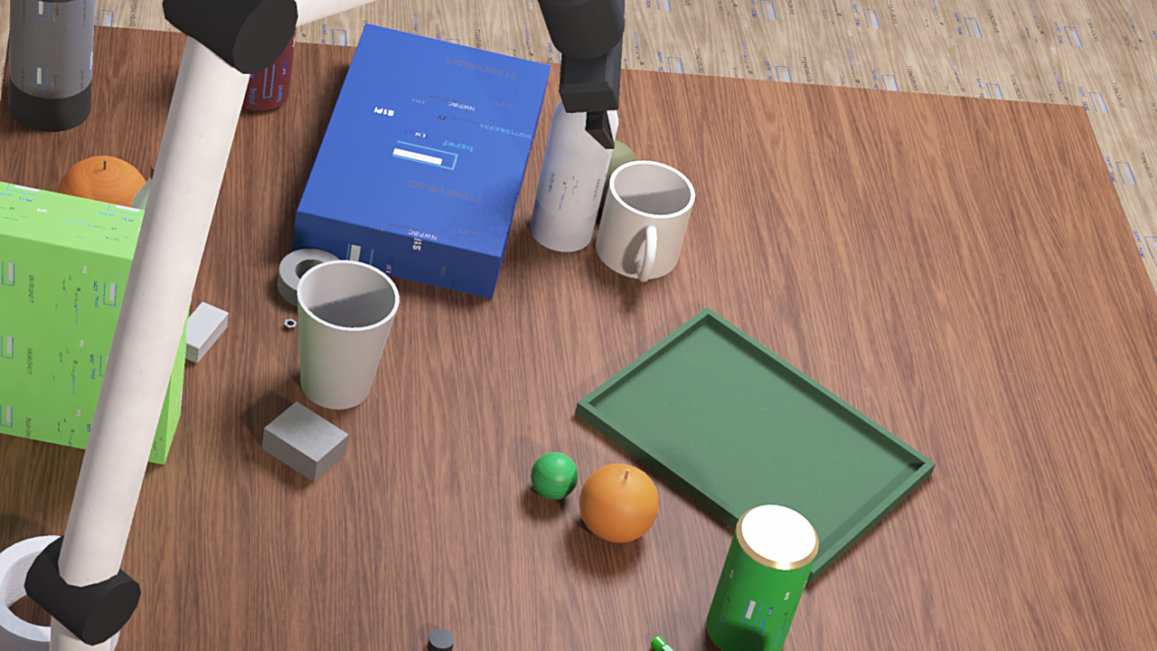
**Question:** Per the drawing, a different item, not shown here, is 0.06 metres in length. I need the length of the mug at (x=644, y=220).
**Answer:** 0.11 metres

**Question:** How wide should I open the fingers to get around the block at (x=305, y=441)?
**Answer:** 0.06 metres

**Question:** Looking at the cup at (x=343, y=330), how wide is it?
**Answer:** 0.07 metres

